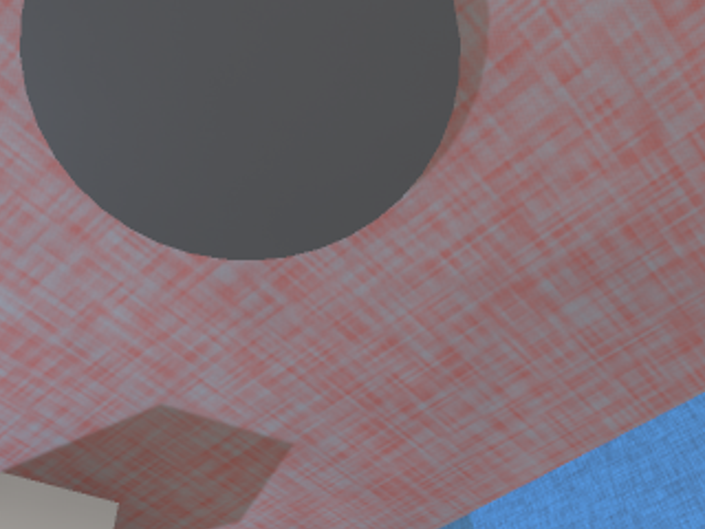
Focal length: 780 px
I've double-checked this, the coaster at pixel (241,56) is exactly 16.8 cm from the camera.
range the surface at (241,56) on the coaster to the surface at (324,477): 14.8 cm
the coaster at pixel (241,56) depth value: 16.8 cm
